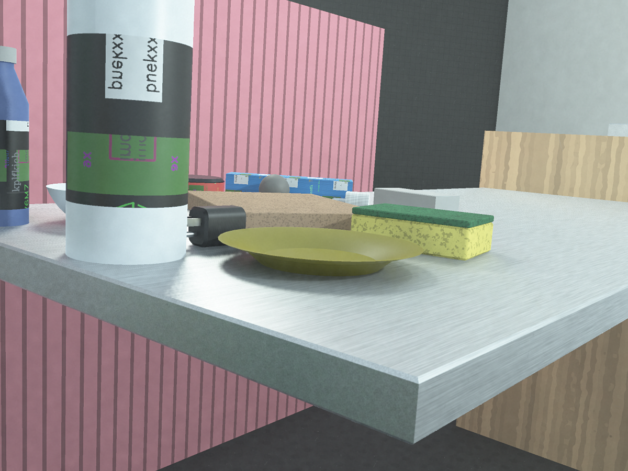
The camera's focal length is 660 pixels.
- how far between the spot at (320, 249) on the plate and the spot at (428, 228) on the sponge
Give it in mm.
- About 100 mm
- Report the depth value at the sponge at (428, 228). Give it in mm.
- About 573 mm
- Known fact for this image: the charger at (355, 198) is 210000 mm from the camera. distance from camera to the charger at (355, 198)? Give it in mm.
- It looks closer to 893 mm, so I'd double-check that 210000 mm.
